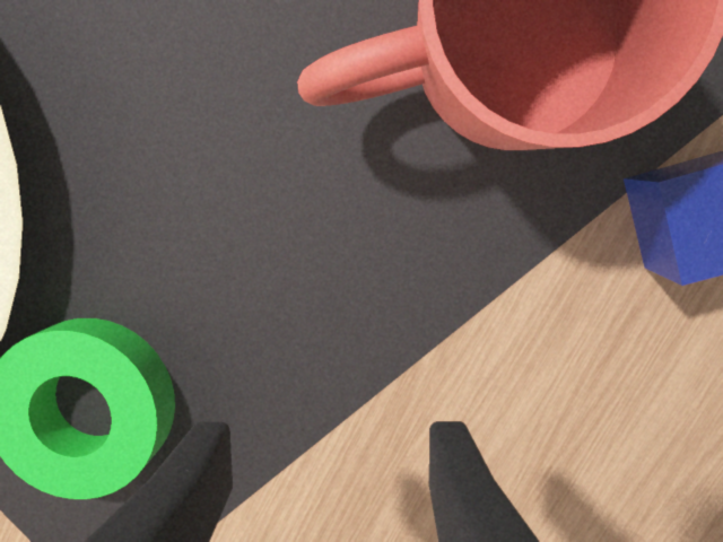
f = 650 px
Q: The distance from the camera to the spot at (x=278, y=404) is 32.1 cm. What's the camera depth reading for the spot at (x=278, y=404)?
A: 32.1 cm.
